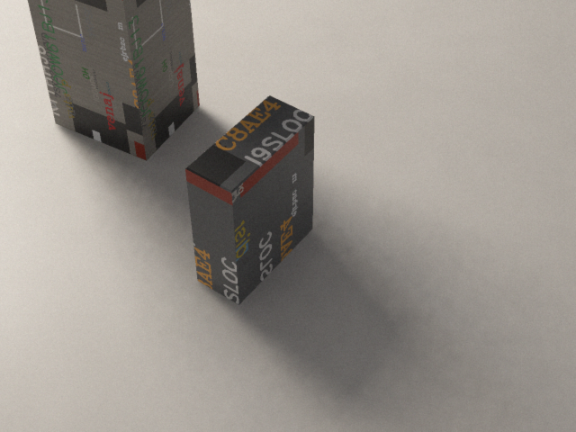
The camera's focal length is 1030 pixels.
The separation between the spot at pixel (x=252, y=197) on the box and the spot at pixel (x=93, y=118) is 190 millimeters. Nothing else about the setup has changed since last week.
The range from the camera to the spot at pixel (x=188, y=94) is 747 millimeters.
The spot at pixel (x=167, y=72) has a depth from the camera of 709 millimeters.
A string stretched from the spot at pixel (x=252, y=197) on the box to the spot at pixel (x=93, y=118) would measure 190 millimeters.
